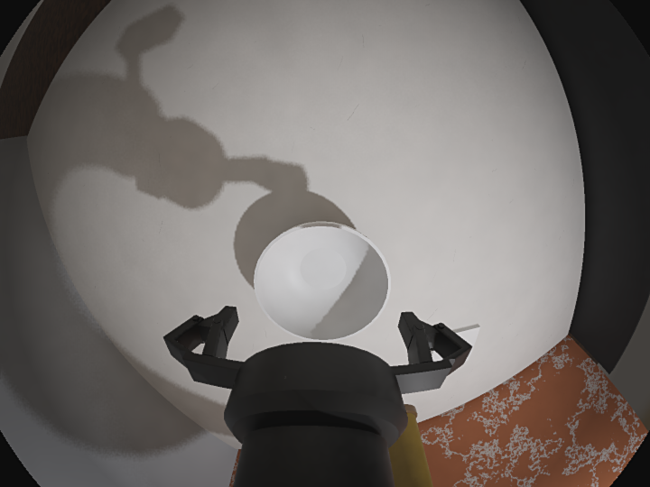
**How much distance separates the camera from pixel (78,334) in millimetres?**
I'd estimate 283 millimeters.

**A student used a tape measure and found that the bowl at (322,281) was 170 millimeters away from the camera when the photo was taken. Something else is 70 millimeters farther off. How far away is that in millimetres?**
That comes to 240 millimeters.

